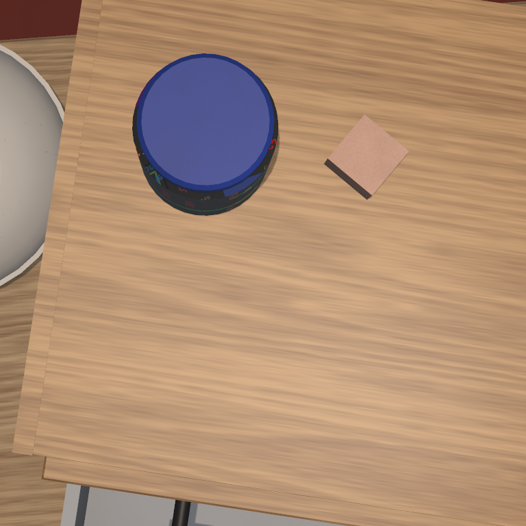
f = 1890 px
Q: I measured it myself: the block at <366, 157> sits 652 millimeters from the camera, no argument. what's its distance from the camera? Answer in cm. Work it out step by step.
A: Depth = 65.2 cm (given)
Answer: 65.2 cm
